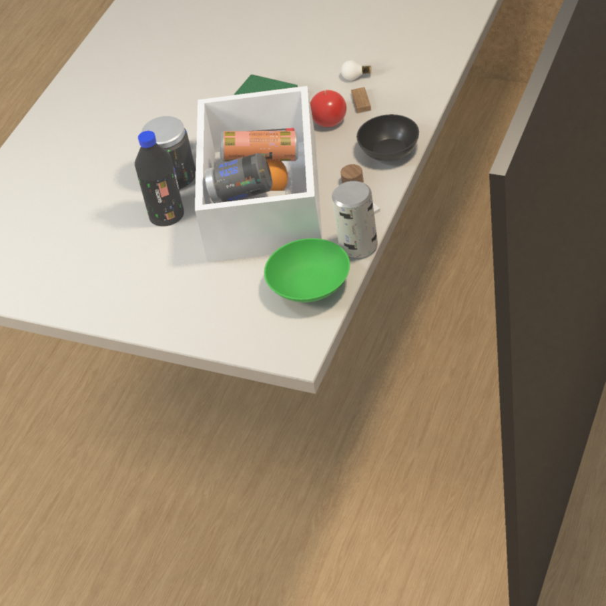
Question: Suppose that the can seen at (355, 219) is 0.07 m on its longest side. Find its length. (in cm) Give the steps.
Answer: Actual span = 7.0 cm, as given
There's nothing to calculate: the length is 7.0 cm.
